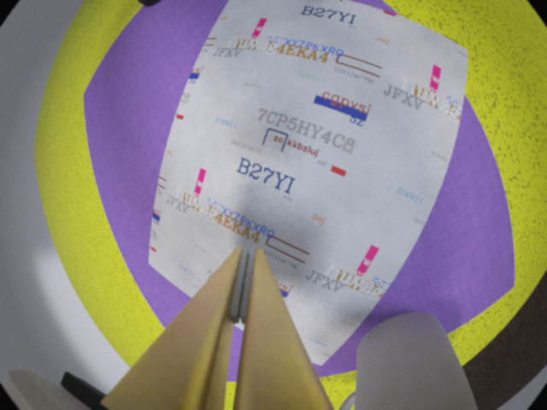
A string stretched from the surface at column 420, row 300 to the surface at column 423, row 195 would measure 7.9 cm.
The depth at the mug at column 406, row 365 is 7.3 cm.
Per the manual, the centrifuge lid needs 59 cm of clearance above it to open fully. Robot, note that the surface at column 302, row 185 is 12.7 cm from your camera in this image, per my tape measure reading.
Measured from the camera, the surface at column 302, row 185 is 12.7 cm away.
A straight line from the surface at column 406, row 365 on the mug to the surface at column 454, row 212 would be 10.1 cm long.
